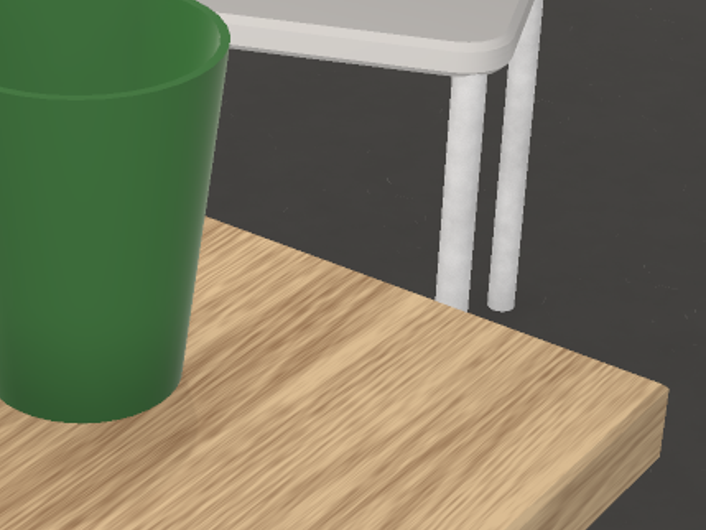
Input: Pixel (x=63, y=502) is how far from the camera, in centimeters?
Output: 61.5 centimetres.
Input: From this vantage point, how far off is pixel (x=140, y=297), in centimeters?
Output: 63 centimetres.
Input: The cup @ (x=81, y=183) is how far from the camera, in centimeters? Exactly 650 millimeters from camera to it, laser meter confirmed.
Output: 65 centimetres.
